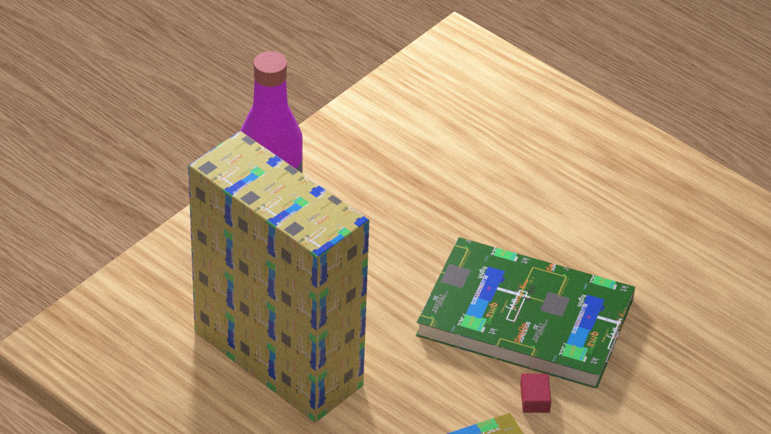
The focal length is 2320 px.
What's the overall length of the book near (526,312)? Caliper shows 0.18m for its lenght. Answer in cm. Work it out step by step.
Real span ≈ 18.0 cm (from the question)
Answer: 18.0 cm
